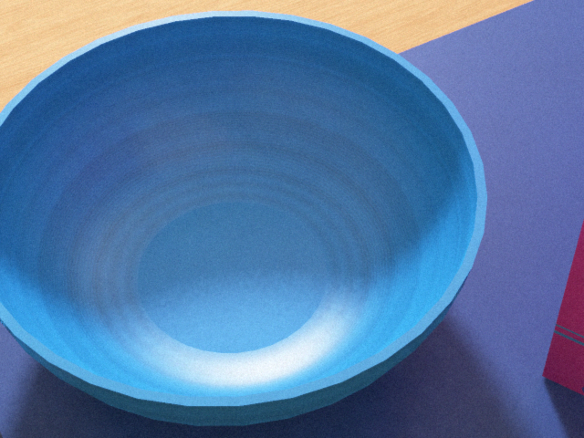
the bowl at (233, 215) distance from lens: 43.8 cm.
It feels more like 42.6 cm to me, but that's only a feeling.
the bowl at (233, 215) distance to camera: 43.8 cm.
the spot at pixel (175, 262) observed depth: 42.5 cm.
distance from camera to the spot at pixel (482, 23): 50.9 cm.
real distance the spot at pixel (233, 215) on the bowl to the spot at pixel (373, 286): 5.9 cm.
